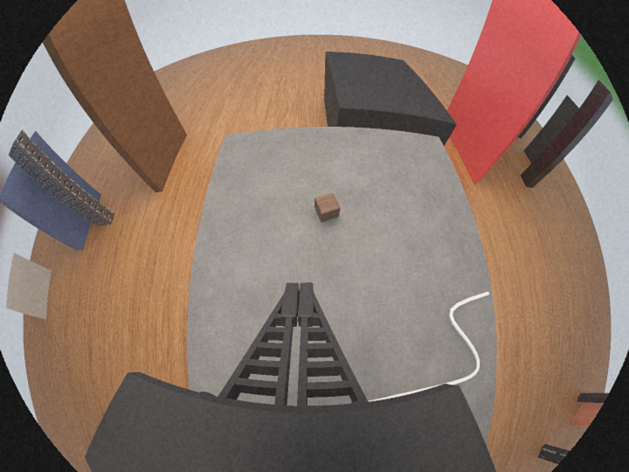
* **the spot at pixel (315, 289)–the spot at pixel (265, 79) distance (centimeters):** 222.5
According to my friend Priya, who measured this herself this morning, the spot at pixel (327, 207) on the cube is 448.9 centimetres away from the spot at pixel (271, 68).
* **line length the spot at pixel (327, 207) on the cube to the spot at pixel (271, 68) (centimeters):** 448.9
